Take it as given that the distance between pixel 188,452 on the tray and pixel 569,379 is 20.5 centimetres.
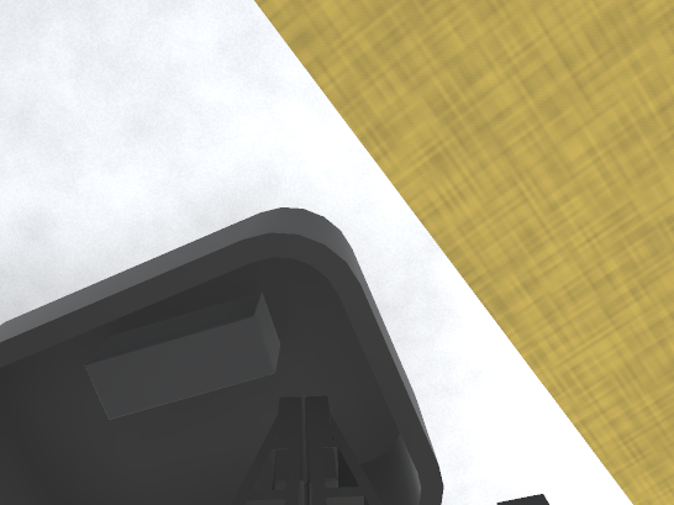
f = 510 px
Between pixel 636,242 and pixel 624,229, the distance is 1 centimetre.
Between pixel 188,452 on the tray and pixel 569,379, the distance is 20.5 centimetres.
